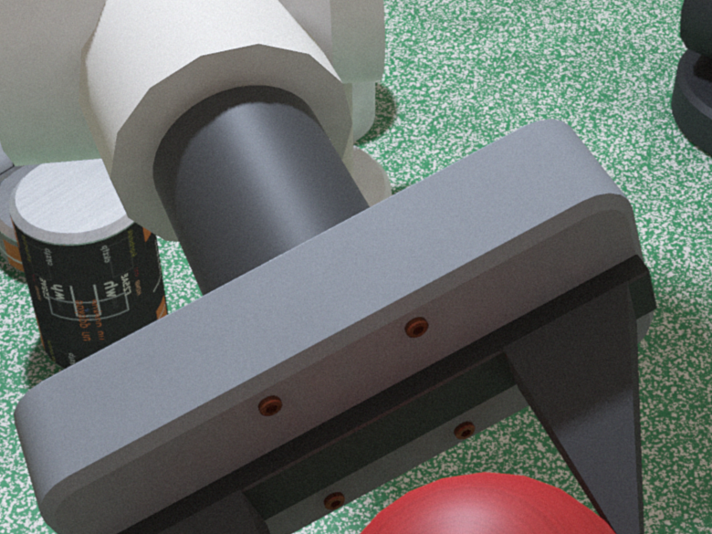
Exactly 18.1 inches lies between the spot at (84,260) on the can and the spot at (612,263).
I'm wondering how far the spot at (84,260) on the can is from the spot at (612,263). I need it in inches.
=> 18.1 inches
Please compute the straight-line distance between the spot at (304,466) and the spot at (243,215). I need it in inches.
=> 2.4 inches
